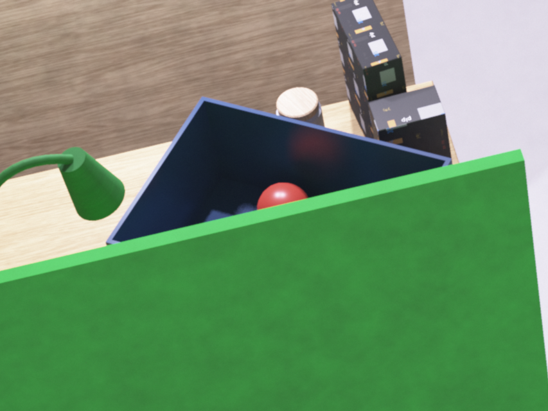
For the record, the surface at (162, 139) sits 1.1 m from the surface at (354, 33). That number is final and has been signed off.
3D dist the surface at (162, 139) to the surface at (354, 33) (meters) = 1.1
